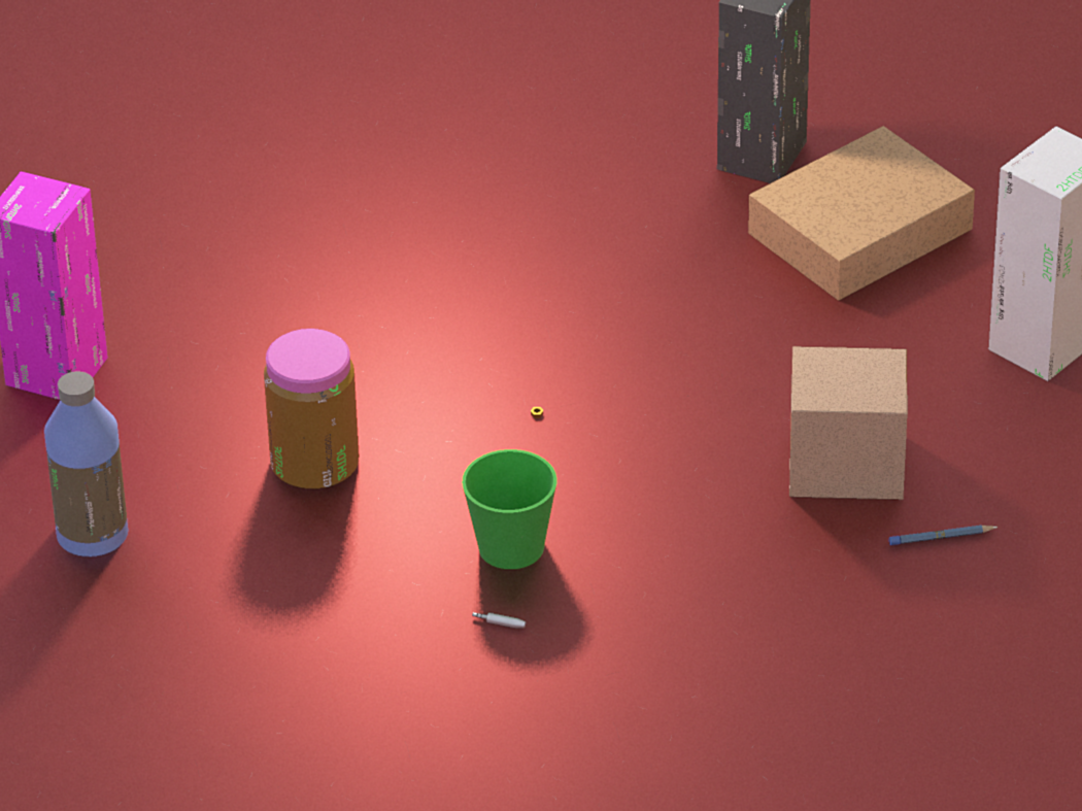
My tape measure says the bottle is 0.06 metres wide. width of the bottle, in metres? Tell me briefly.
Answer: From what you told me, 0.06 metres.
